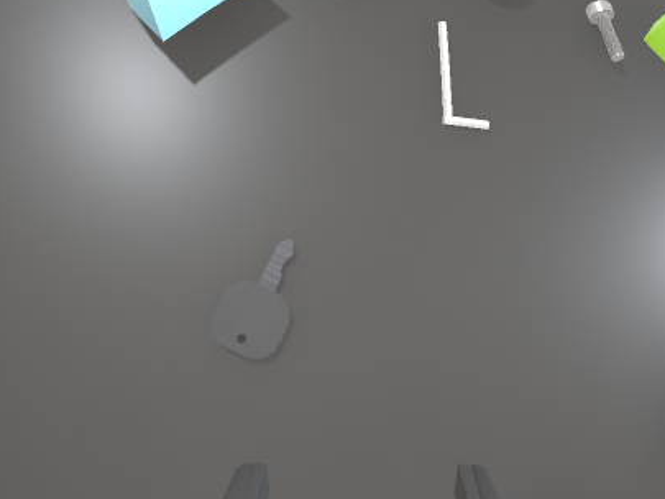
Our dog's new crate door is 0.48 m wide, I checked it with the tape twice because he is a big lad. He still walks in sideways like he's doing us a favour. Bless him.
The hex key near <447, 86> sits 0.209 m from the camera.
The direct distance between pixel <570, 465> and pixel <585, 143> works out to 0.151 m.
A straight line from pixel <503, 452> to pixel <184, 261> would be 0.151 m long.
